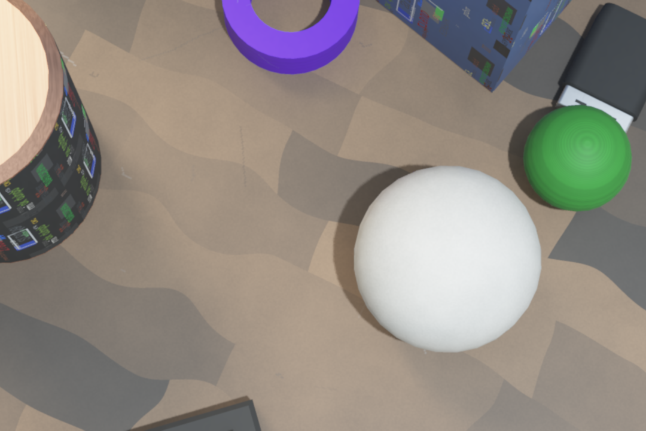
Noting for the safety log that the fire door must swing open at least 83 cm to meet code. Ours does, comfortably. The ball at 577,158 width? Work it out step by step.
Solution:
Distance from the camera ≈ 55.9 cm
Edges: (523, 158), (631, 158)
Apparent span = 631 − 523 = 108 px
Focal length ≈ 1520 px
True span = distance from the camera × apparent span ÷ focal length = 55.9 × 108 ÷ 1520 = 4.0 cm
